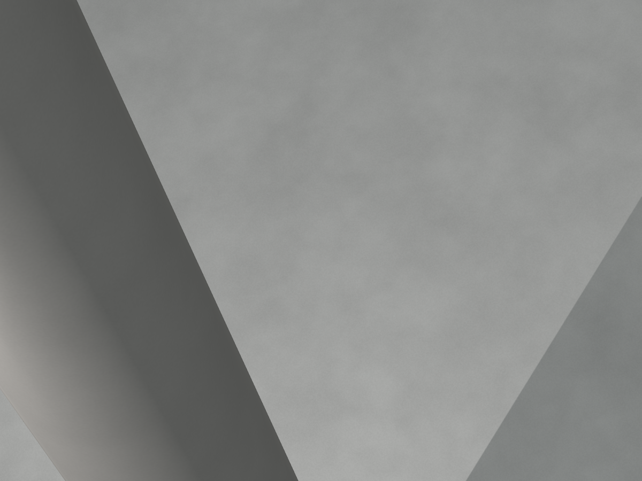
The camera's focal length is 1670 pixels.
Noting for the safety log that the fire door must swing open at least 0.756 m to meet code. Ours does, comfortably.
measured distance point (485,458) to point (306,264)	0.158 m
